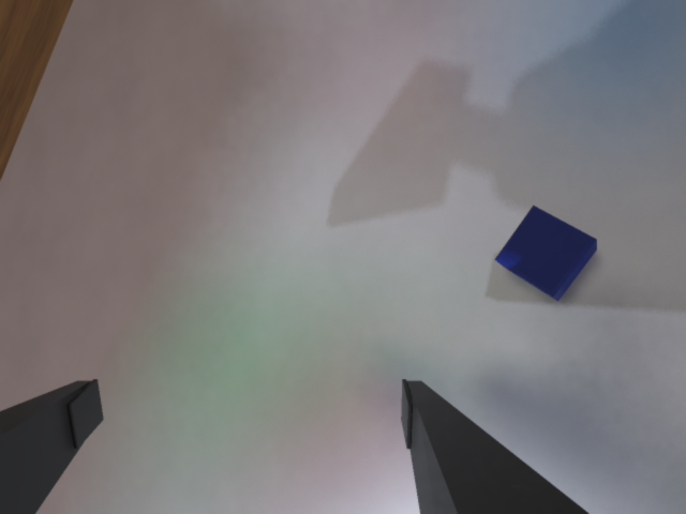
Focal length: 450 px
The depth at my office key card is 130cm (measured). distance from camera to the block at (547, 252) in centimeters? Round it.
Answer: 15
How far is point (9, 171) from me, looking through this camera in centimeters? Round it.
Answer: 39
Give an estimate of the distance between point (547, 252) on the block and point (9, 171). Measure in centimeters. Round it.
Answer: 44
